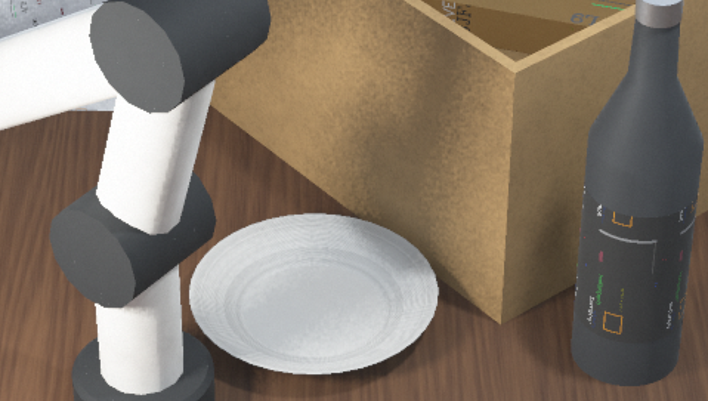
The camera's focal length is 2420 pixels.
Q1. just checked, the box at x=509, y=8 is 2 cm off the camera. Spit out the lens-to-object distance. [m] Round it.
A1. It looks closer to 2 metres, so I'd double-check that 2 cm.

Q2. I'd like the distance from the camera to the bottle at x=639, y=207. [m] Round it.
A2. 1.6 metres.

